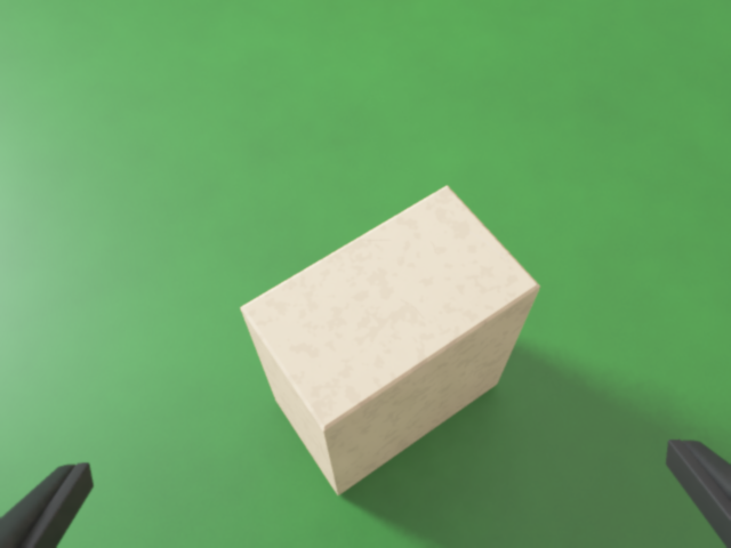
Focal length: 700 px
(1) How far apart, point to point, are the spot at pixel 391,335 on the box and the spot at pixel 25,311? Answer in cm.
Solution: 16.1 centimetres
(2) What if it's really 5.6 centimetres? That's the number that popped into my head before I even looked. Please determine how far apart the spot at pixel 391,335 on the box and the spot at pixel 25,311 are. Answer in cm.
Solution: 16.1 centimetres
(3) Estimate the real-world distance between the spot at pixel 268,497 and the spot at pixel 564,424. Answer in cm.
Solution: 10.3 centimetres
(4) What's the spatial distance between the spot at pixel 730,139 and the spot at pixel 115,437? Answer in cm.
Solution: 27.3 centimetres
